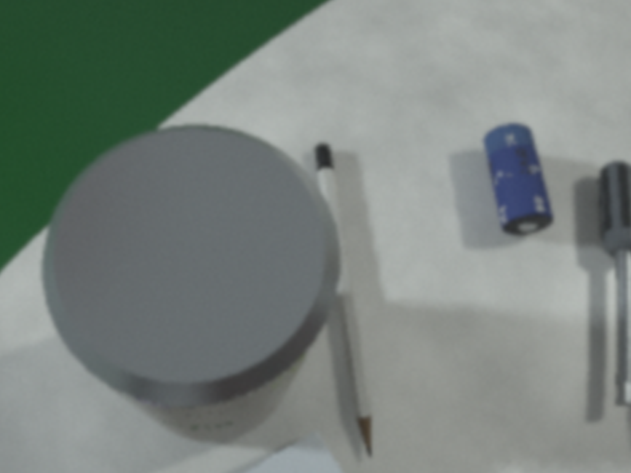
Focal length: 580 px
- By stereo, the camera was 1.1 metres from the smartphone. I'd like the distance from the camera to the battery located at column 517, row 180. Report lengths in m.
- In camera coordinates, the battery located at column 517, row 180 has a depth of 0.258 metres.
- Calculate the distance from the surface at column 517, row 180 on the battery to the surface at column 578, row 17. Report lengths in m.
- In the real scene, the surface at column 517, row 180 on the battery and the surface at column 578, row 17 are separated by 0.184 metres, point to point.
